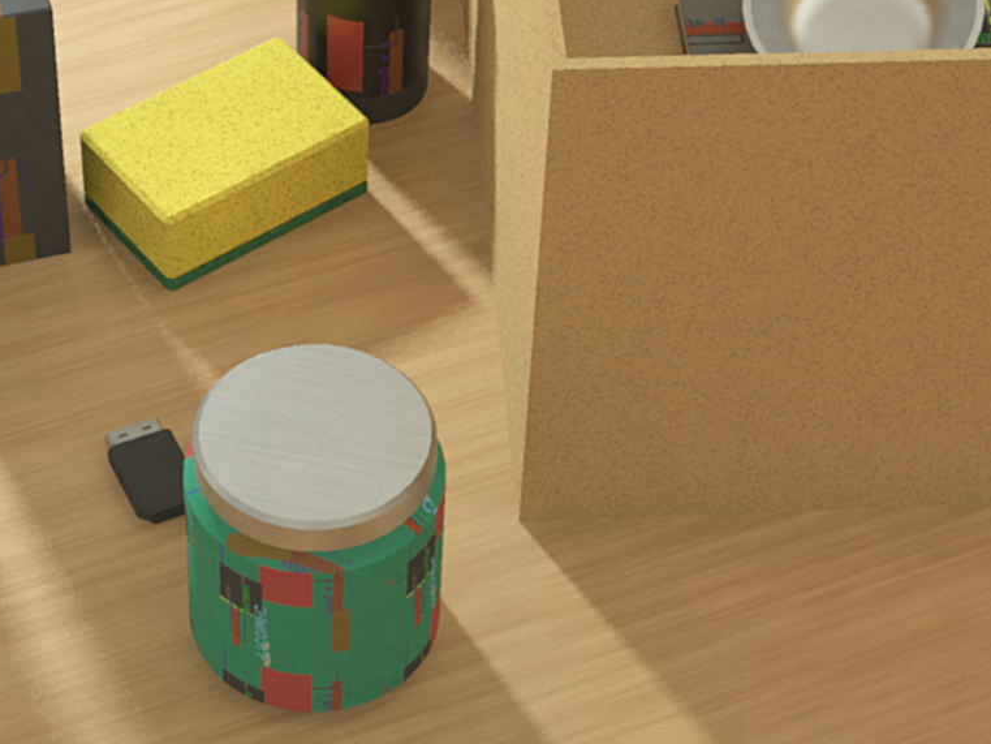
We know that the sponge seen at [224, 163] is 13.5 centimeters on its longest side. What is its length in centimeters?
13.5 centimeters end to end.

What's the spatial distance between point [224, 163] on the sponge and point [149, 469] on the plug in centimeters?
I get 17 centimeters.

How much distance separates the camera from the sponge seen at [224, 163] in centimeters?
The camera is 158.7 centimeters from the sponge seen at [224, 163].

